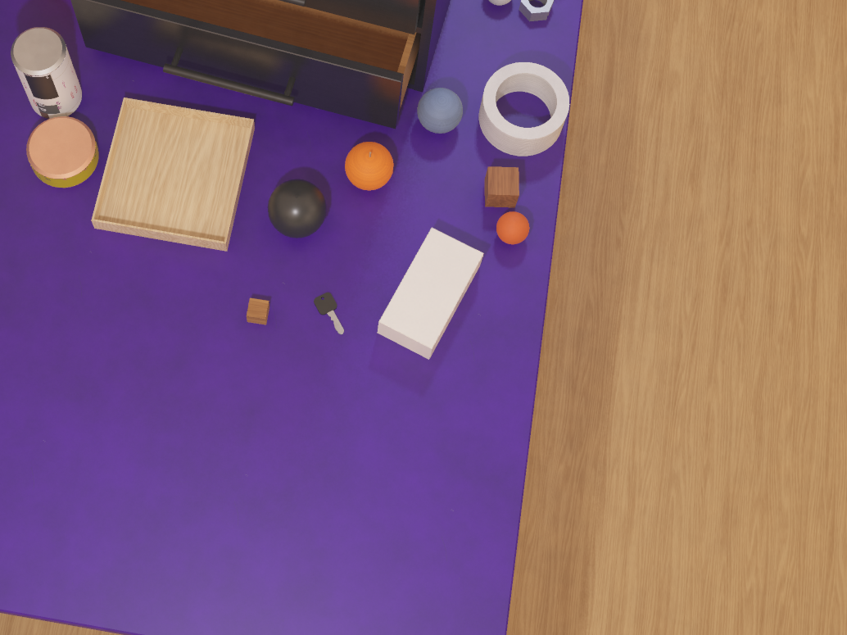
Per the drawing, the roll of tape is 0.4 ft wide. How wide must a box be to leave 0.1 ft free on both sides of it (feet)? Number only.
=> 0.6
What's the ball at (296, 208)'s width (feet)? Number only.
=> 0.3
